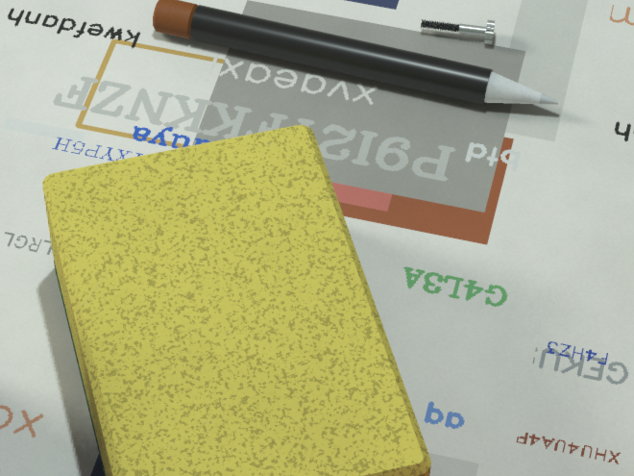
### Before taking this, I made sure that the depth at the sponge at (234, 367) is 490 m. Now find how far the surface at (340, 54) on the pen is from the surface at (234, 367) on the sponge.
141 millimetres

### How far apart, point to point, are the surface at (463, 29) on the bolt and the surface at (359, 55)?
36 millimetres

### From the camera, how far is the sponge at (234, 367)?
Roughly 491 millimetres. The 490 m figure must have the wrong number or unit.

